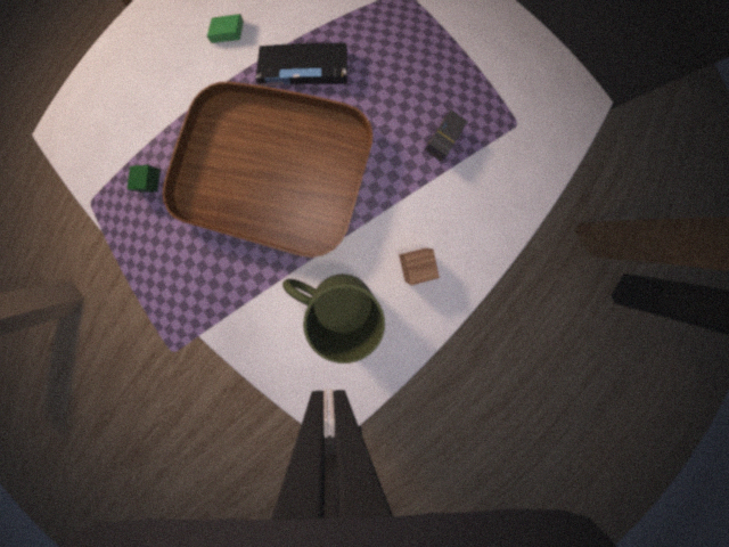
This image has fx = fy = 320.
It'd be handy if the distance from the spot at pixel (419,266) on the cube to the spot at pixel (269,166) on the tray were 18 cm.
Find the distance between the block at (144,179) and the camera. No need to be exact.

34 cm

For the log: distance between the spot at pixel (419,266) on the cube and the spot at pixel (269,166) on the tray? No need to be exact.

23 cm

